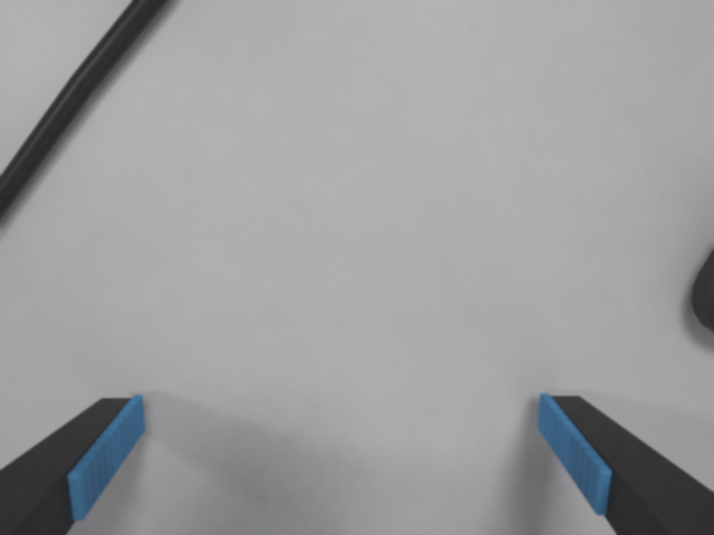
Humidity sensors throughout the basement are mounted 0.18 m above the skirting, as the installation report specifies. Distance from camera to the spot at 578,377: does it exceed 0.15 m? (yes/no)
no
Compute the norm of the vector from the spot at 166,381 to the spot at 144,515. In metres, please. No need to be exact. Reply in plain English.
Between the spot at 166,381 and the spot at 144,515, the distance is 0.03 m.
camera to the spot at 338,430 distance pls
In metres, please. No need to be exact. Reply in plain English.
Relative to the camera, the spot at 338,430 sits at a depth of 0.13 m.
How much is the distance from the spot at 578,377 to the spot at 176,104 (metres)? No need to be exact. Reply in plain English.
The spot at 578,377 and the spot at 176,104 are 0.1 m apart.
